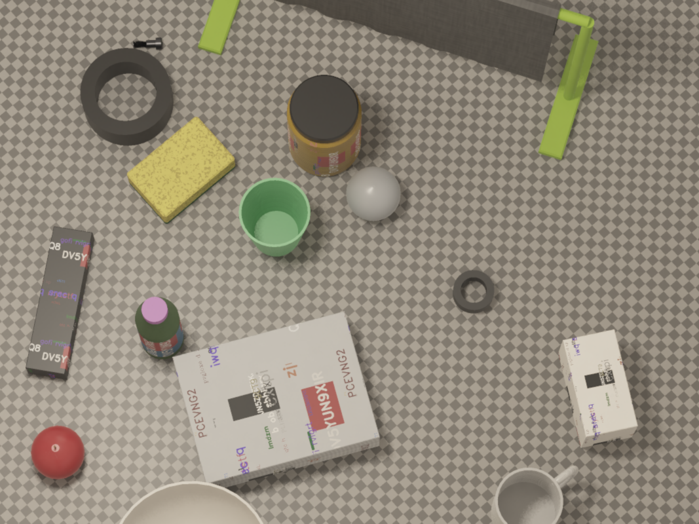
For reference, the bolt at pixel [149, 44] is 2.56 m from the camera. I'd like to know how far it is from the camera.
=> 2.56 m
